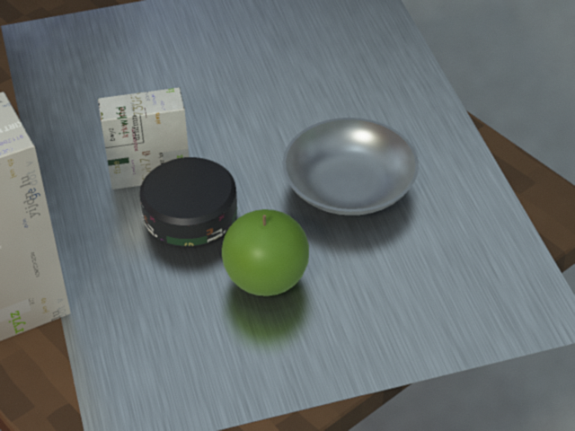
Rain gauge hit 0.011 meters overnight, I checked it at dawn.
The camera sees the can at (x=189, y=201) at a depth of 1.079 meters.
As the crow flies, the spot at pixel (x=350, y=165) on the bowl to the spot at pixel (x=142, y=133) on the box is 0.197 meters.
